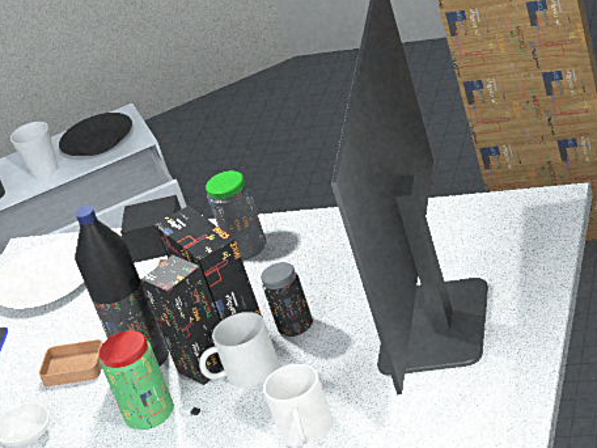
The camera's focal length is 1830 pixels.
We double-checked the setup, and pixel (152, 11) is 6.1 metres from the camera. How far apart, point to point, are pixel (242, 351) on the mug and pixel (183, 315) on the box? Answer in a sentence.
The Euclidean distance from pixel (242, 351) on the mug to pixel (183, 315) on the box measures 0.13 metres.
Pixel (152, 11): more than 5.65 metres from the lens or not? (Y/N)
Y.
